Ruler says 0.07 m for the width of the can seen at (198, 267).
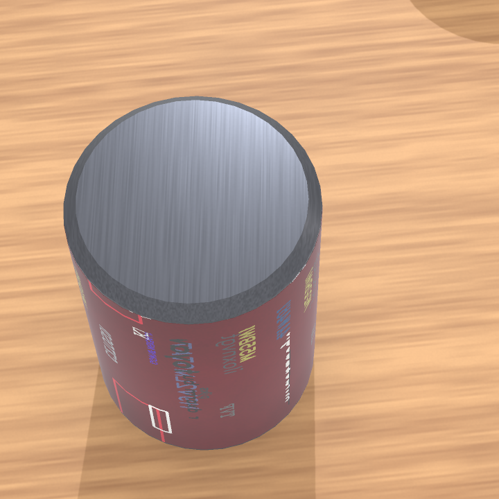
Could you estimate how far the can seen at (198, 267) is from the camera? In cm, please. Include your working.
True size = 7.0 cm (as stated)
Endpoints: (83, 303), (320, 240)
Size in pixels = sqrt((320 - 83)^2 + (303 - 240)^2) = 245 px
Focal length: about 1500 px
Distance from the camera = focal length * true size / size in pixels = 1500 * 7.0 / 245 = 42.9 cm
